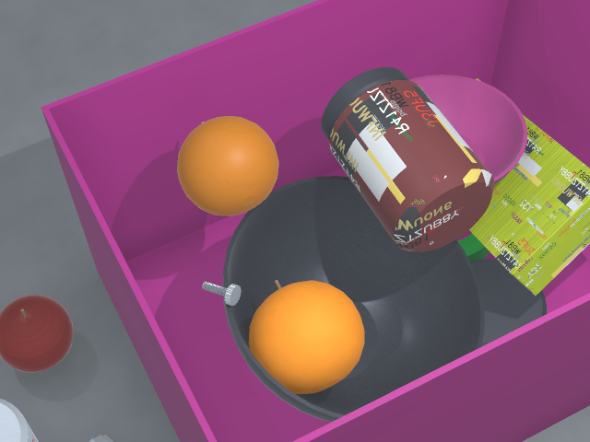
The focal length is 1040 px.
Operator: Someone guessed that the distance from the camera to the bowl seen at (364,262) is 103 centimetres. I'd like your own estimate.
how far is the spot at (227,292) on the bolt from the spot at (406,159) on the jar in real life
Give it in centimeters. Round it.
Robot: approx. 15 centimetres
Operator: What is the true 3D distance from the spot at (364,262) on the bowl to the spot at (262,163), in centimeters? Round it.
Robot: approx. 15 centimetres
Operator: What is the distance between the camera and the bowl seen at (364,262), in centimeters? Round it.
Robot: approx. 82 centimetres
